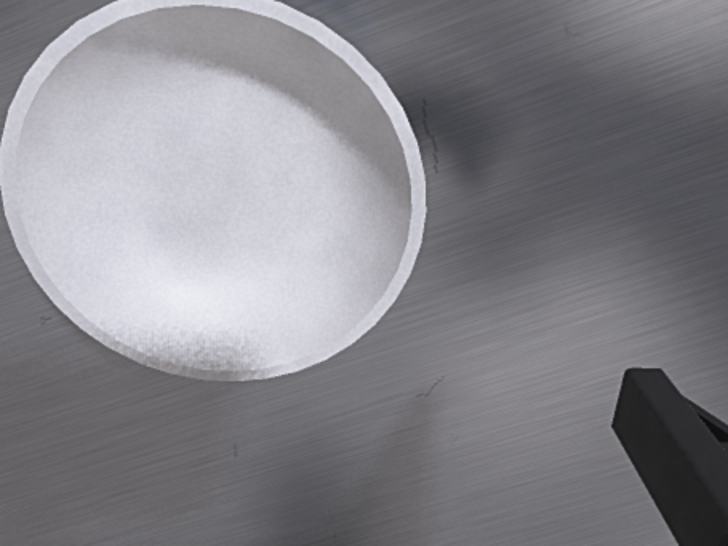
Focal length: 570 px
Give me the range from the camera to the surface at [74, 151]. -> 120 millimeters.
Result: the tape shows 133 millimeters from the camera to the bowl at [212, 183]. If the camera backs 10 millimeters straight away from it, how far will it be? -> 143 millimeters.
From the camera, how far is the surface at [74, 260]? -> 128 millimeters.
